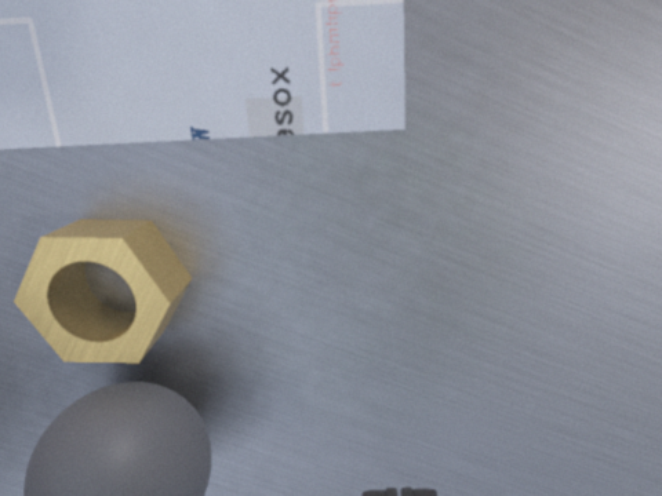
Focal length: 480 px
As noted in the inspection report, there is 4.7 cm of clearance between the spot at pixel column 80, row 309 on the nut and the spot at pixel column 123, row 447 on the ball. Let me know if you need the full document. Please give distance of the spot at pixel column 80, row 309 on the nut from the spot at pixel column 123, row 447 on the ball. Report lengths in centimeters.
4.7 cm
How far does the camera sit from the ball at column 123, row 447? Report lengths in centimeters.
around 13.1 cm
